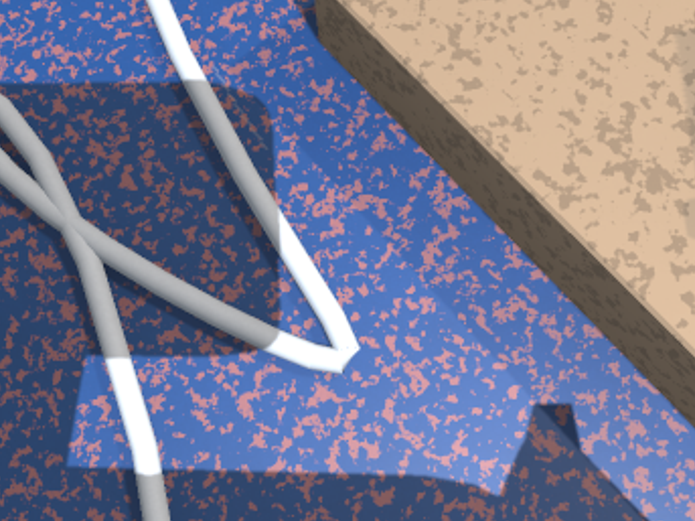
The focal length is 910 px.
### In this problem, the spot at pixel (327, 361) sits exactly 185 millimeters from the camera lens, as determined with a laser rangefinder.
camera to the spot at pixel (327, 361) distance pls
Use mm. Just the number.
185

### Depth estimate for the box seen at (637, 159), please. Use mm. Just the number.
171

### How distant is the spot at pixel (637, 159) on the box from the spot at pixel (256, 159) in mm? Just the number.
81

